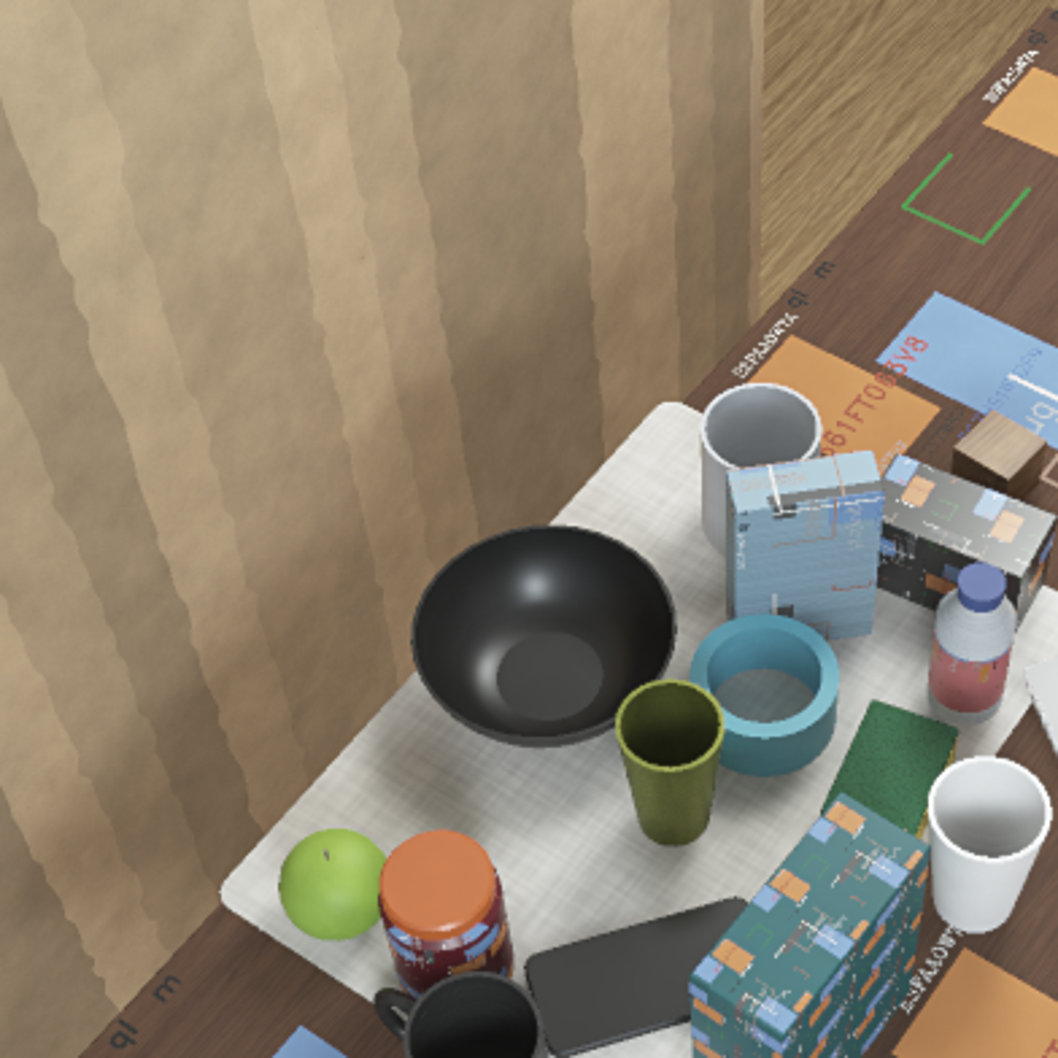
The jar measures 0.07m across.
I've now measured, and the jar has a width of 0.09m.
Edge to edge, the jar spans 0.09m.
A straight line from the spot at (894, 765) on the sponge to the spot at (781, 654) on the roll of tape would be 0.16m long.
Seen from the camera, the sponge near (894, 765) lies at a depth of 1.79m.
